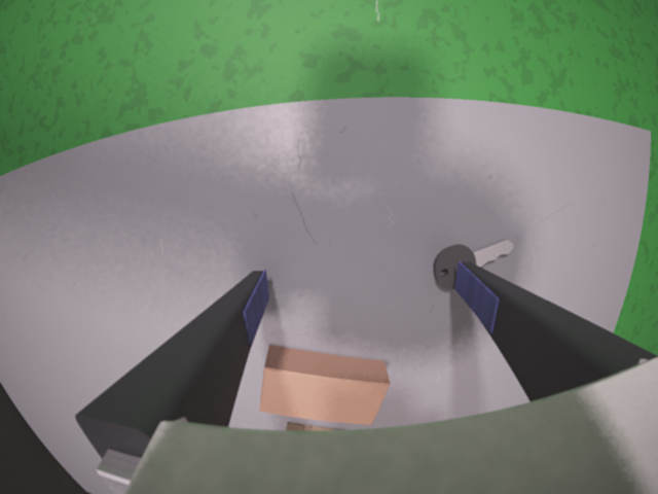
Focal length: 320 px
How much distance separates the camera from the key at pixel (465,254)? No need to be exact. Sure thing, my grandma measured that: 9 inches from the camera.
9 inches
